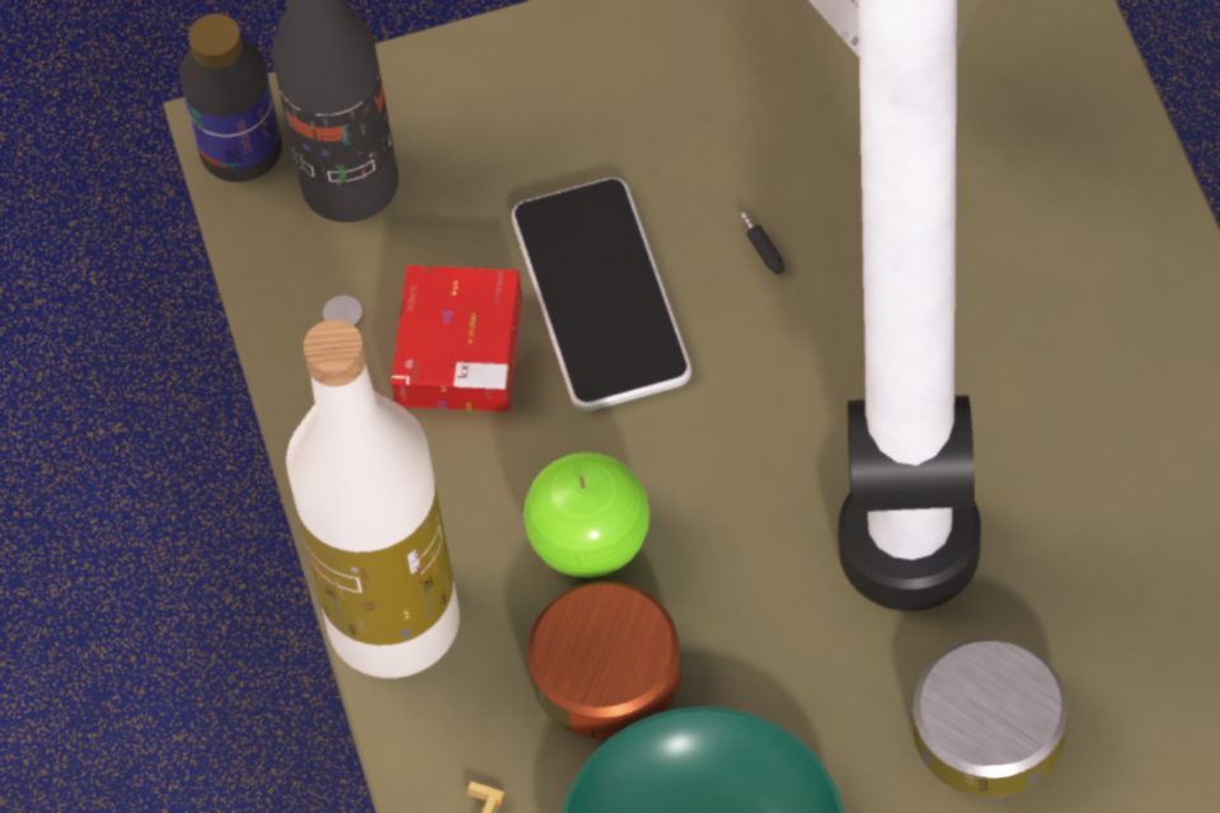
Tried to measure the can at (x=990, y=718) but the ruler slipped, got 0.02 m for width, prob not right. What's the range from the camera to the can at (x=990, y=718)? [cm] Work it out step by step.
Physical size ≈ 8.3 cm
Opposite edges: (914, 714), (1067, 721)
Size in pixels = √((1067 - 914)² + (721 - 714)²) = 153 px
Focal length ≈ 4170 px
Distance = focal length × physical size / size in pixels = 4170 × 8.3 / 153 = 226.2 cm
